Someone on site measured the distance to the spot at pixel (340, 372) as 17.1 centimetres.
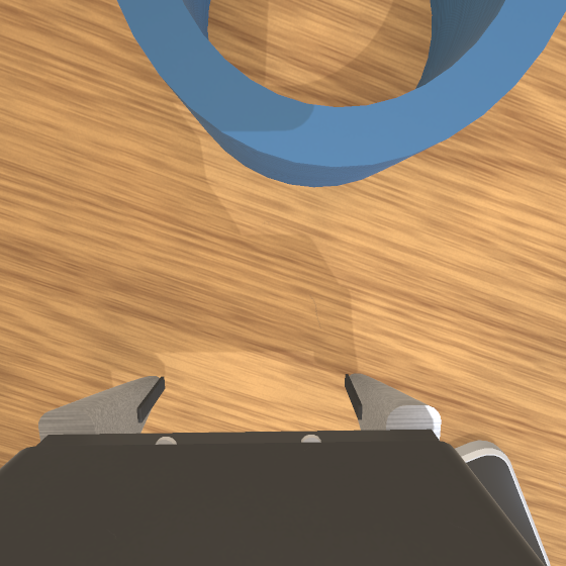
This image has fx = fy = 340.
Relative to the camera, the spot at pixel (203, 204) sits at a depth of 15.5 centimetres.
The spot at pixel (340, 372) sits 17.1 centimetres from the camera.
